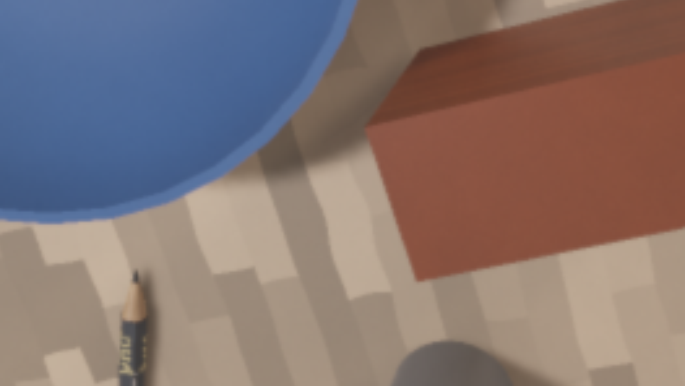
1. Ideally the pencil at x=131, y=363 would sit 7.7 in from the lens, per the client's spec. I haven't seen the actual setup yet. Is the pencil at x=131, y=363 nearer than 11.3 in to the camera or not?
No.
